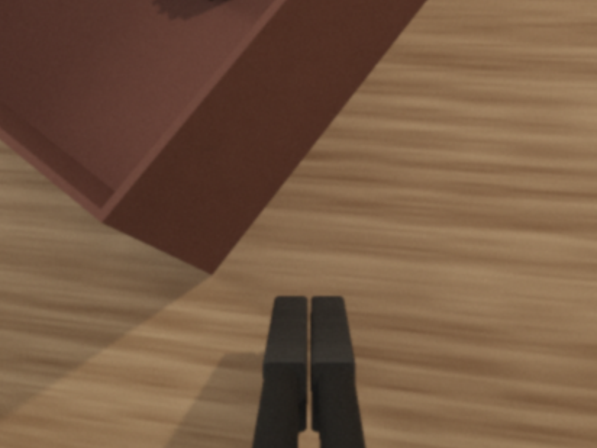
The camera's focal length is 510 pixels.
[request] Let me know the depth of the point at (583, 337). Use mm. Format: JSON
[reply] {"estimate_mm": 156}
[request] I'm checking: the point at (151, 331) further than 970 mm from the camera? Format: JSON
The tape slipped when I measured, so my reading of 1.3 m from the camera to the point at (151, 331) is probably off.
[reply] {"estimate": false}
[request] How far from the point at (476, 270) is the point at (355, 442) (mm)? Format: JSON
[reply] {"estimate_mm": 95}
